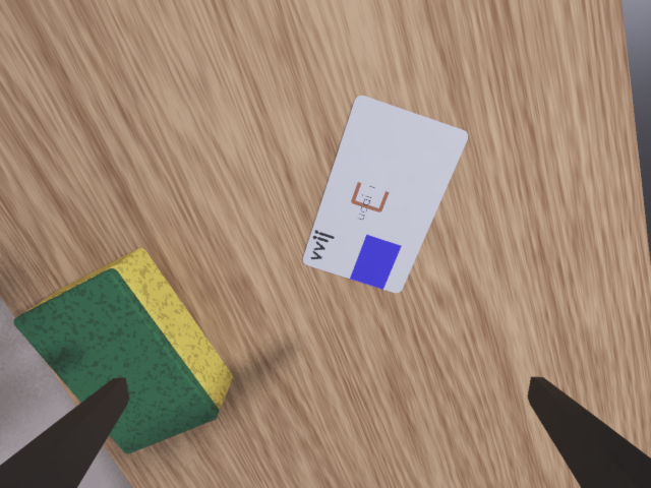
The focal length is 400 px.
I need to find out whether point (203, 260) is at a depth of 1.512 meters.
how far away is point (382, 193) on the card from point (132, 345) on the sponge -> approx 0.138 meters
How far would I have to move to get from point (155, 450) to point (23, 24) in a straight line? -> The distance is about 0.242 meters.
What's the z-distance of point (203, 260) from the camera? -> The depth is 0.207 meters.
